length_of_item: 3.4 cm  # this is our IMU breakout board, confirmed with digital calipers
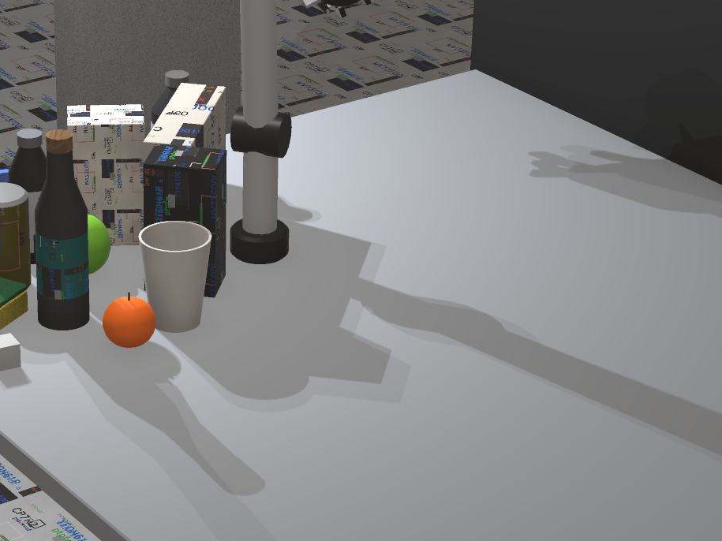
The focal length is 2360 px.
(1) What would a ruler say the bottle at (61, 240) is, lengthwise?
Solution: 24 cm
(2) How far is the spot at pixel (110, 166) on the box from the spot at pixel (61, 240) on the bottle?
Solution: 23 cm
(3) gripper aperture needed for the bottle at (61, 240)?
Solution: 6 cm
